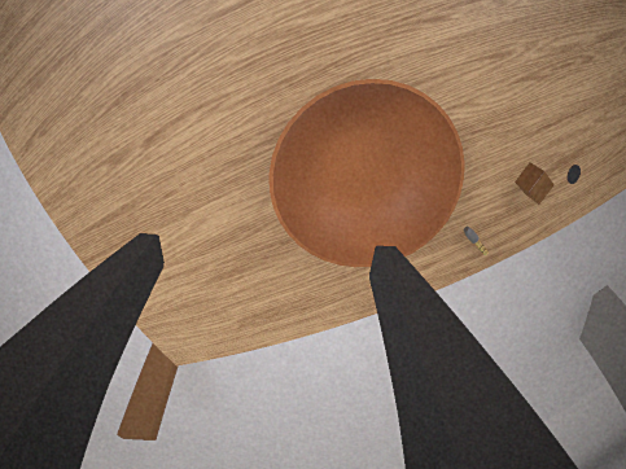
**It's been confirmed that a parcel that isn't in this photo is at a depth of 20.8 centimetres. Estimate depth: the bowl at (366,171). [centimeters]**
Close to 27.2 centimetres.

